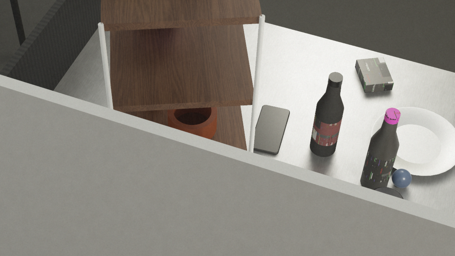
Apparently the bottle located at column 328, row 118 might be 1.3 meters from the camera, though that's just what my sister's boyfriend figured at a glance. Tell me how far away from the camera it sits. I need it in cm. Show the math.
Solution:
Actual span ≈ 5.8 cm
Edge pixels: (315, 111), (342, 117)
Span in pixels = sqrt((342 - 315)^2 + (117 - 111)^2) = 28 px
Focal length ≈ 800 px
Depth = focal length * actual span / span in pixels = 800 * 5.8 / 28 = 165.7 cm
